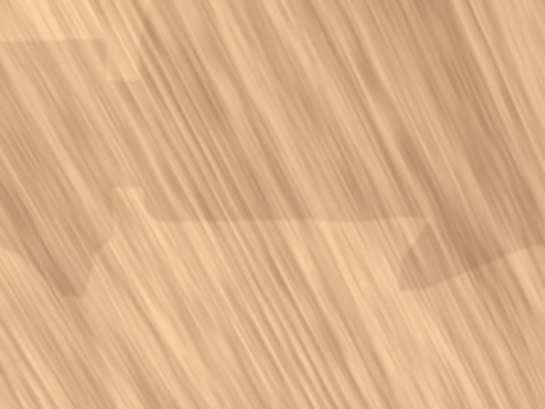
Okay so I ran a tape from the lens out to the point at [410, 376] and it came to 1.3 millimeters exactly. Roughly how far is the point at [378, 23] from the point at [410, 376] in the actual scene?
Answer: 73 millimeters
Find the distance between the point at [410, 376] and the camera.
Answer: I think there's been a mix-up: it looks like 177 millimeters, not 1.3 millimeters.
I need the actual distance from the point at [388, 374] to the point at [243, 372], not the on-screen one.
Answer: 31 millimeters
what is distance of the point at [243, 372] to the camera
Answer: 175 millimeters
